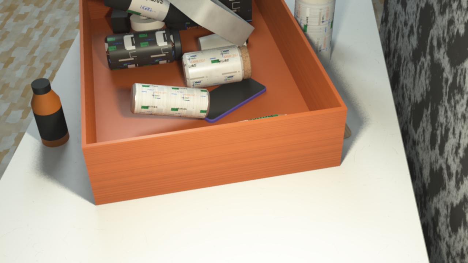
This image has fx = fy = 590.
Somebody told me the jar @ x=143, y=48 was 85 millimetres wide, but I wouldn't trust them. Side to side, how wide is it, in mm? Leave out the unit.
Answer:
68
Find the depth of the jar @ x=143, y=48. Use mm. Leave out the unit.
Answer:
1168
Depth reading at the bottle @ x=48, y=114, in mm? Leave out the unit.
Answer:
991
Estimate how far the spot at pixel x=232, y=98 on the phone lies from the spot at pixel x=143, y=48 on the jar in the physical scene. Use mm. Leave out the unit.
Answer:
209
